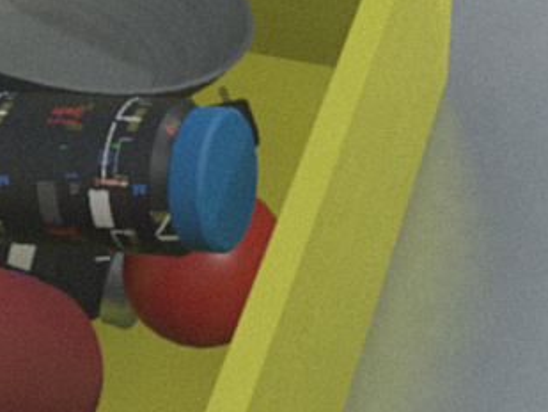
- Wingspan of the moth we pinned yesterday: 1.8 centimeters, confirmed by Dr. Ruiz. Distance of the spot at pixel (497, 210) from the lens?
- 71.8 centimeters
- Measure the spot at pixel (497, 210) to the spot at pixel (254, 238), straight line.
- 17.7 centimeters
